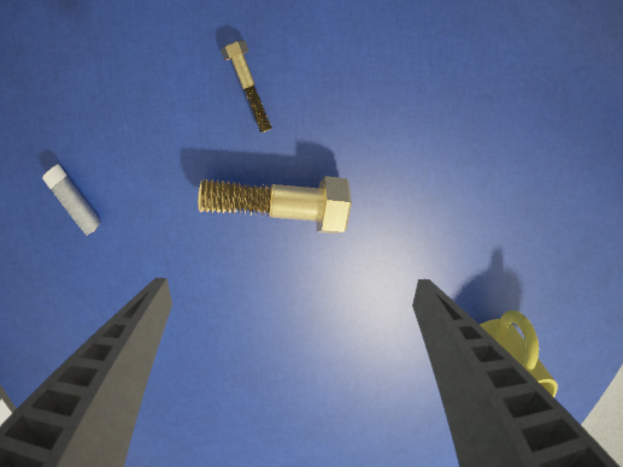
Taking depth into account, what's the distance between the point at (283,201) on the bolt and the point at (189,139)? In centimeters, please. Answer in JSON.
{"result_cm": 6.9}
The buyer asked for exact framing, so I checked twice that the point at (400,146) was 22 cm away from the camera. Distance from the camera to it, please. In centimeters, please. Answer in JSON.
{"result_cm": 22}
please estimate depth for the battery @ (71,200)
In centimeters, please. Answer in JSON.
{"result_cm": 19.6}
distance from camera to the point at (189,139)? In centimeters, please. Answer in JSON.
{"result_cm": 20.4}
